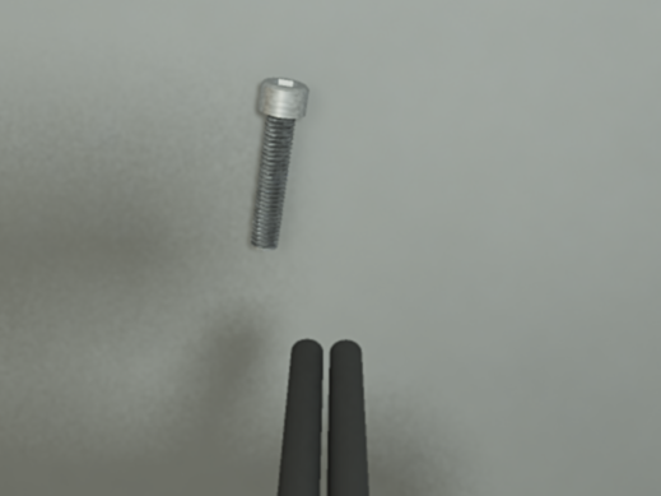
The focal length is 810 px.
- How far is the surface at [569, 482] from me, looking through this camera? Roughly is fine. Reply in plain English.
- Close to 0.33 m.
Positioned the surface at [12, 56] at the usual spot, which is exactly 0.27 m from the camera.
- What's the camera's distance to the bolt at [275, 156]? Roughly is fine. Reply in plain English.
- That's 0.27 m.
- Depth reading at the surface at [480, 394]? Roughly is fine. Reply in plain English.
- The depth is 0.33 m.
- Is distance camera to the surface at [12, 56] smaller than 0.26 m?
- No
